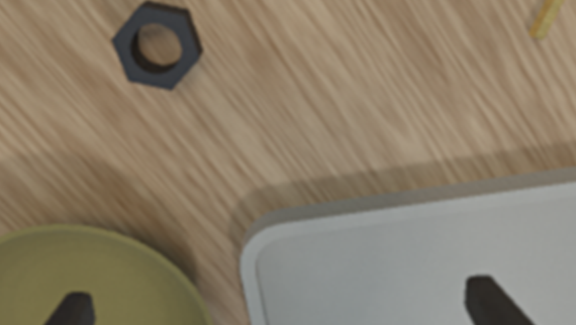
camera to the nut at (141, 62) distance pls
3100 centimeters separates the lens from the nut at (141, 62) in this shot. About 26 centimeters, going by the photo. Is 3100 centimeters a typo?
